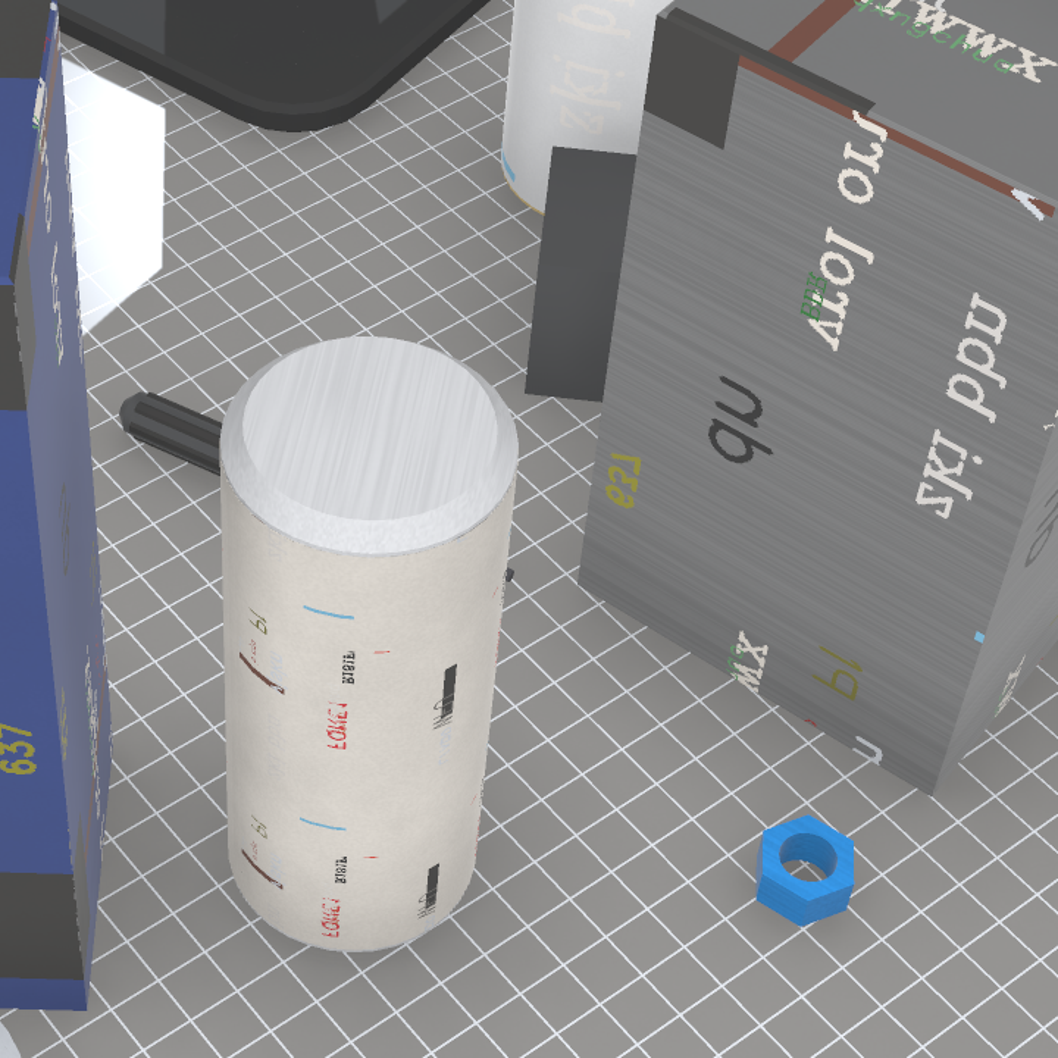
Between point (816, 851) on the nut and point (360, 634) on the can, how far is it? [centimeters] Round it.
15 centimeters.
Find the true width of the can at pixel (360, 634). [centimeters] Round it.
5 centimeters.
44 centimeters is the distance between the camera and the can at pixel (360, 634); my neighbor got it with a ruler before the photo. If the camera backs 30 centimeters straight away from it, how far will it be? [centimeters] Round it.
74 centimeters.
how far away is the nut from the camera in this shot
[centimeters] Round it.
53 centimeters.
